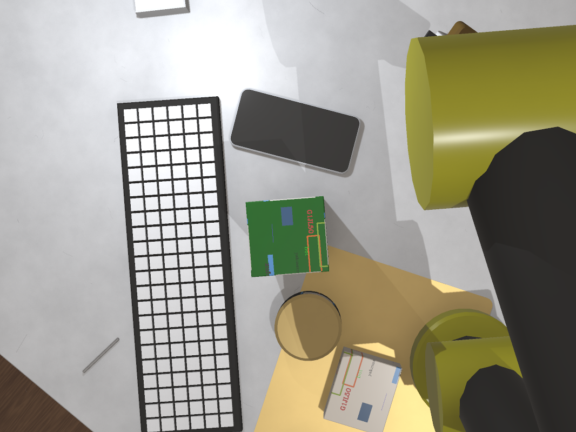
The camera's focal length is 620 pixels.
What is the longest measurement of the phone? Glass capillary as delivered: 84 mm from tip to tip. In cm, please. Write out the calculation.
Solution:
Depth ≈ 80.4 cm
Edges: (235, 115), (354, 146)
Size in pixels = √((354 - 235)² + (146 - 115)²) = 123 px
Actual size = depth · size in pixels / focal length = 80.4 · 123 / 620 = 16.0 cm
